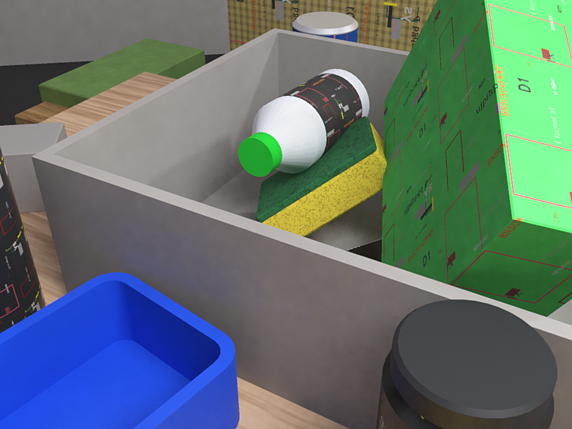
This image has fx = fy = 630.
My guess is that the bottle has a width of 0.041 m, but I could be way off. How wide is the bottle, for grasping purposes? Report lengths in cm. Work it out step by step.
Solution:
Distance from the camera: about 48.5 cm
Opposite edges: (280, 96), (324, 153)
Span in pixels = sqrt((324 - 280)^2 + (153 - 96)^2) = 72 px
Real span = distance from the camera * span in pixels / focal length = 48.5 * 72 / 630 = 5.5 cm
